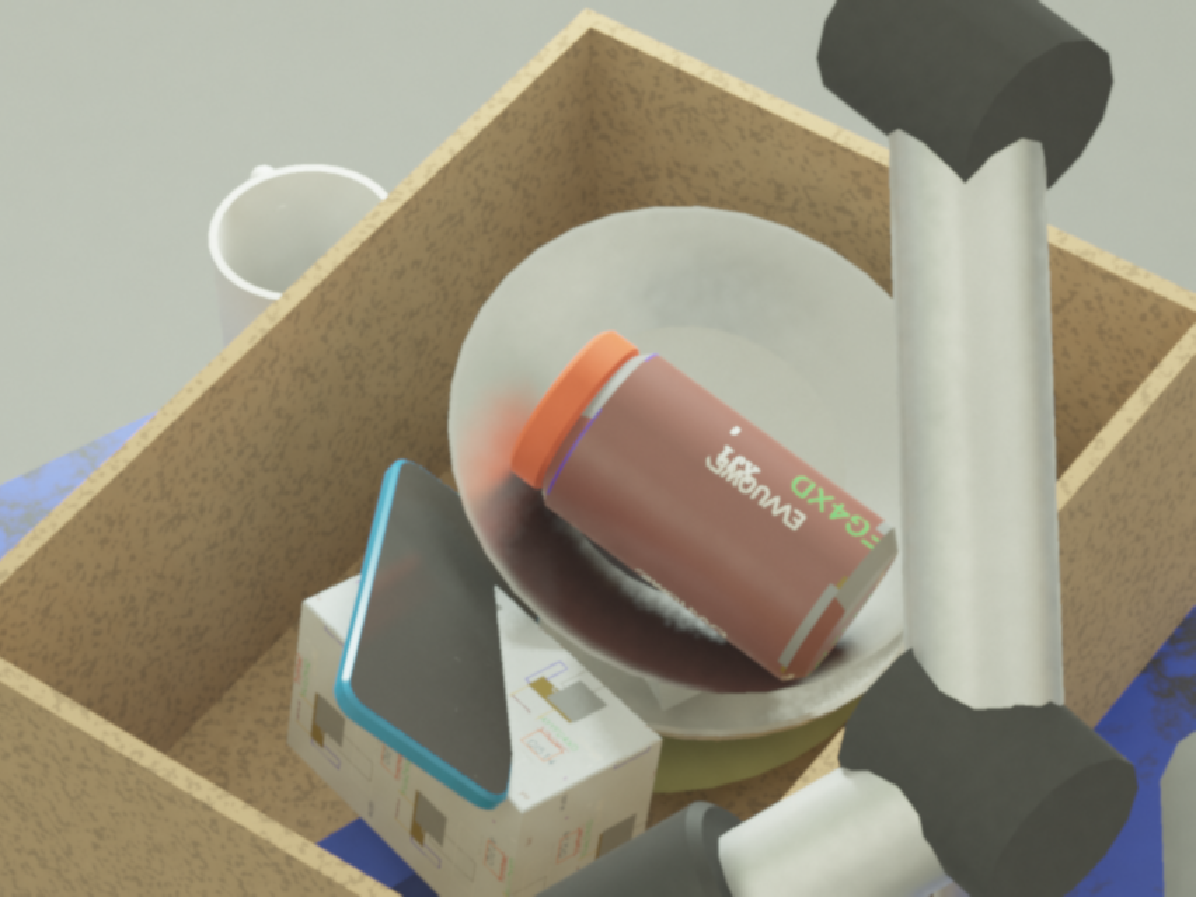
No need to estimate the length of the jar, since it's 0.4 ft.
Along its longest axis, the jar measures 0.4 ft.
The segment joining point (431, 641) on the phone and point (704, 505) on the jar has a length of 0.3 ft.
